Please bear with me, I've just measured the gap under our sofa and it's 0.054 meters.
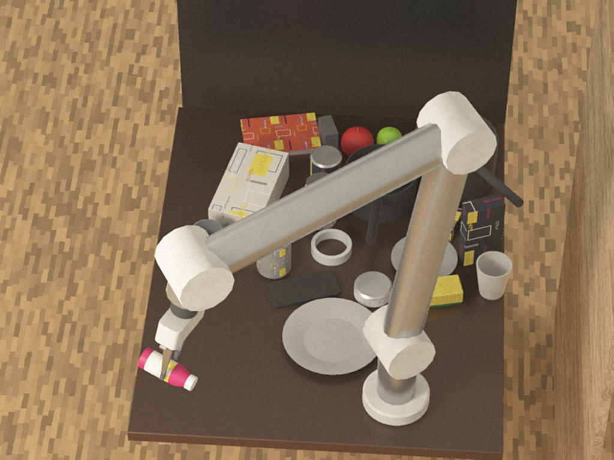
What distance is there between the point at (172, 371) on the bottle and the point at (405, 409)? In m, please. 0.62 meters
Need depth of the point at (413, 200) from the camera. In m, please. 4.99 meters
